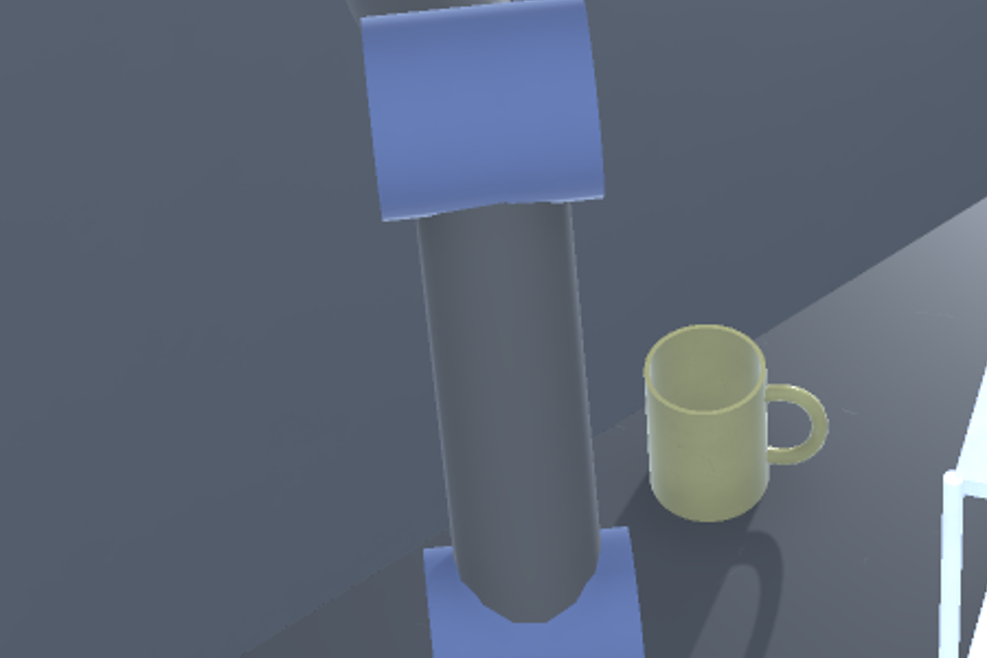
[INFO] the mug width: 0.1m.
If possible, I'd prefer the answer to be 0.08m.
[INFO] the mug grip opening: 0.1m.
